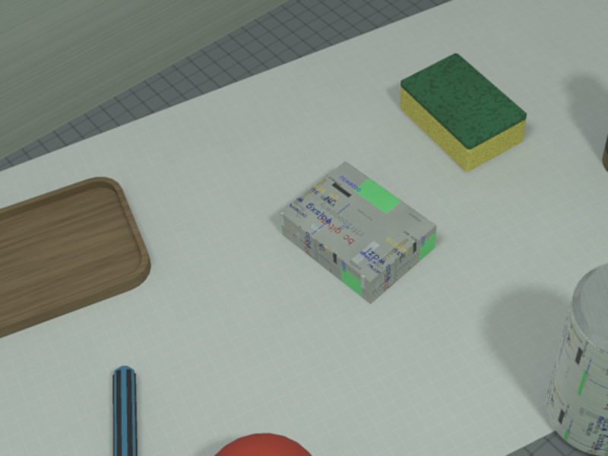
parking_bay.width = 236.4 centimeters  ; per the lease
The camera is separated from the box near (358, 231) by 71.3 centimeters.
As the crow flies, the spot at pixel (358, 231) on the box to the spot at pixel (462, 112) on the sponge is 13.9 centimeters.
